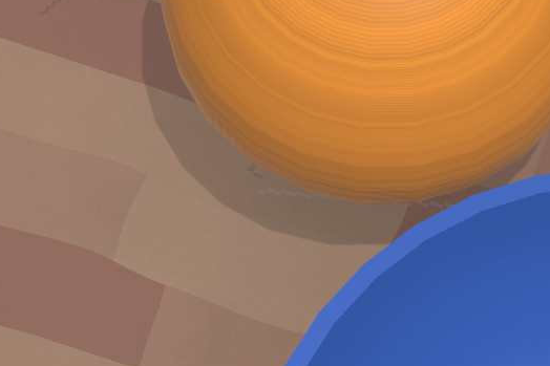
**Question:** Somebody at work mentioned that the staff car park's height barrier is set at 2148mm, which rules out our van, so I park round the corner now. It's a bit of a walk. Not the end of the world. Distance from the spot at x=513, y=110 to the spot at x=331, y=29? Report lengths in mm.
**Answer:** It's about 33mm.

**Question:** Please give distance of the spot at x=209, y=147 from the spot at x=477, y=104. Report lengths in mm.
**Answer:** Just about 70mm.

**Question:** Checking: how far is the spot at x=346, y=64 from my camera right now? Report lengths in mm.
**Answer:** Roughly 352mm from the viewpoint.

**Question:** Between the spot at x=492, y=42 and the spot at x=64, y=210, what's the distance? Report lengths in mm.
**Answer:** That's roughly 94mm.

